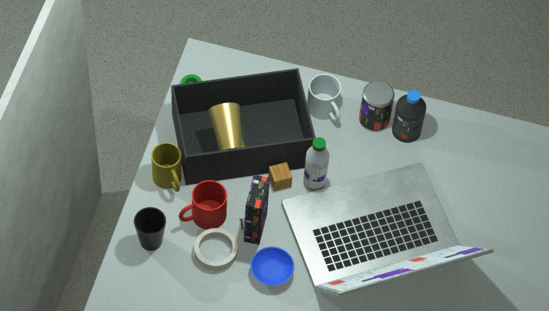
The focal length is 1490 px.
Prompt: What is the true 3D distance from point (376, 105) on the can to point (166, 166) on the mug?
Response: 0.51 m

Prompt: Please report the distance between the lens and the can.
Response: 3.45 m

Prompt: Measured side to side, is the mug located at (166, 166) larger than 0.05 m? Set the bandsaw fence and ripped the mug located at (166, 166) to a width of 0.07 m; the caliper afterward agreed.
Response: Yep

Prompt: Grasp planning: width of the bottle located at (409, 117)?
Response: 0.07 m

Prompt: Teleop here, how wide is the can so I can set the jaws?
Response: 0.08 m

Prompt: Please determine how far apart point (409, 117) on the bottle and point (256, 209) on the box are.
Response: 0.5 m

